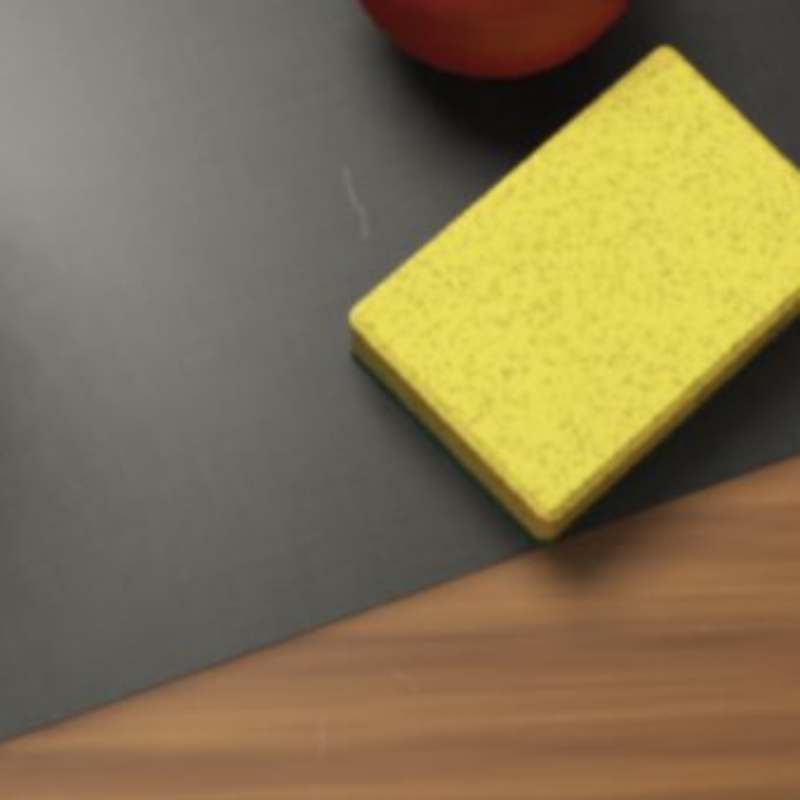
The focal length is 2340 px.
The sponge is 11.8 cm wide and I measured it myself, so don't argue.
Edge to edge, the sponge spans 11.8 cm.
